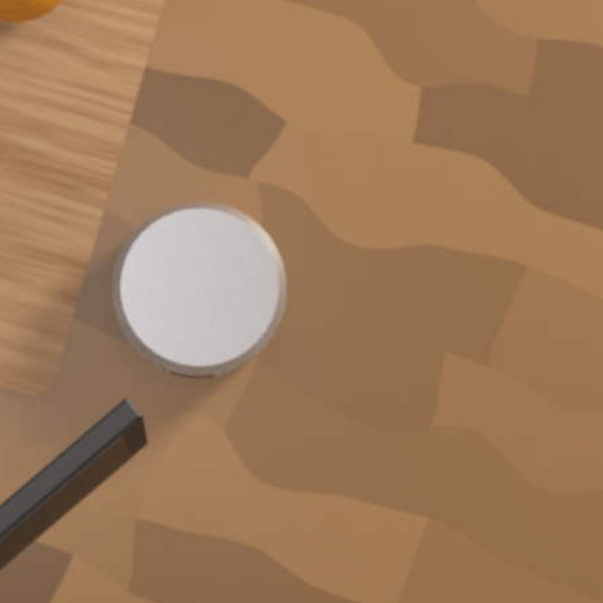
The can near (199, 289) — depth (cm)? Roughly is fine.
approximately 117 cm
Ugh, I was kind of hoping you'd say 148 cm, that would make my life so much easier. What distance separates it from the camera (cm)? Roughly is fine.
approximately 117 cm
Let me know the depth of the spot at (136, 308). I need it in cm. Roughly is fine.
approximately 117 cm
